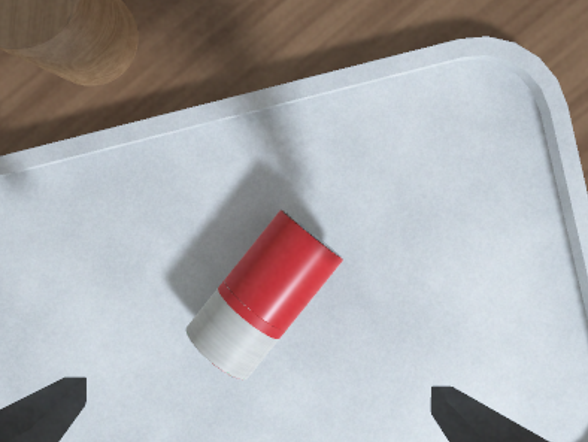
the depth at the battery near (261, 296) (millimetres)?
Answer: About 182 mm.
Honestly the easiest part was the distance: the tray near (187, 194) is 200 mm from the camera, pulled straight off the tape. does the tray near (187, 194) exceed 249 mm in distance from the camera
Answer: no
